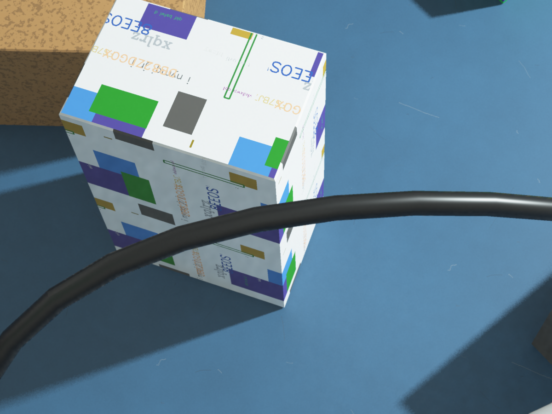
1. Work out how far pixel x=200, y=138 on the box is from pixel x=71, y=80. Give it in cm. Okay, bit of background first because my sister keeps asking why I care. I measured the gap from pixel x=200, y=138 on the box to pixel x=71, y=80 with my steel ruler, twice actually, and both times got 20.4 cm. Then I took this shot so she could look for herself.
20.4
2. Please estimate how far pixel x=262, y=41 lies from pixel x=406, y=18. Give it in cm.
26.7
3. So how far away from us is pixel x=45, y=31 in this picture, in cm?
73
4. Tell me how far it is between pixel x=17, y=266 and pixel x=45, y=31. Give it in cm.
16.4
